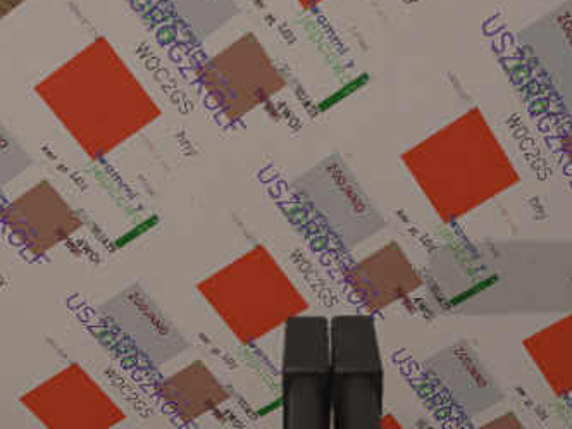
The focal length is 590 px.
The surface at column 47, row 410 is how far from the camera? approx. 180mm
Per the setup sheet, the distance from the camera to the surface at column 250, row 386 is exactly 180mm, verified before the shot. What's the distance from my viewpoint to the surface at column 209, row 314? approx. 172mm
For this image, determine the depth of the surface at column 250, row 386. 180mm
